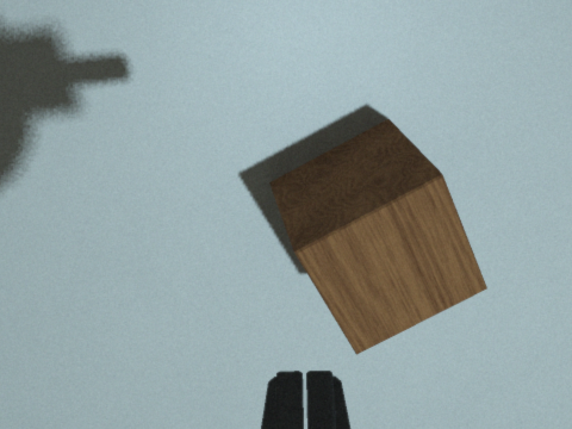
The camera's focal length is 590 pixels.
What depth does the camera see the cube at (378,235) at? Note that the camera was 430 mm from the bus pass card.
around 221 mm
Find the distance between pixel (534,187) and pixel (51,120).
around 231 mm
